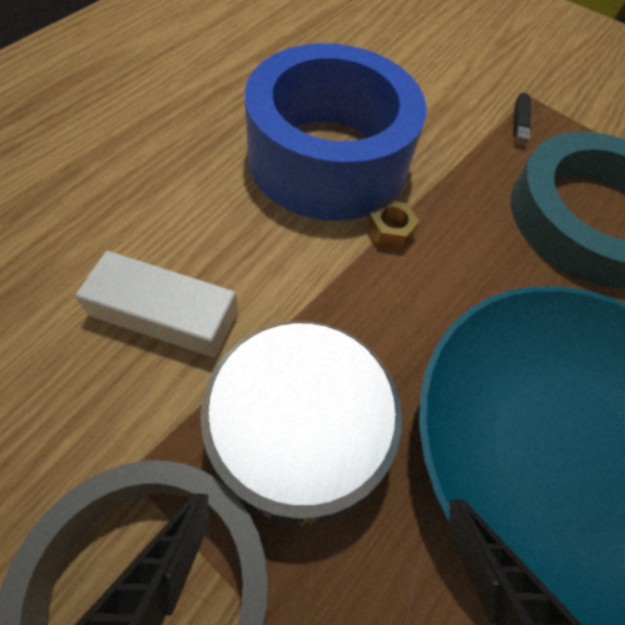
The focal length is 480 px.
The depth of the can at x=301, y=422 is 7.7 in.
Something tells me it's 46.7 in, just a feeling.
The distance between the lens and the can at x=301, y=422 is 7.7 in.
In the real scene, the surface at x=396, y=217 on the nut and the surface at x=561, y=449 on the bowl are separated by 6.1 in, point to point.
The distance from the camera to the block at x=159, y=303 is 9.2 in.
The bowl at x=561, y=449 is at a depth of 9 in.
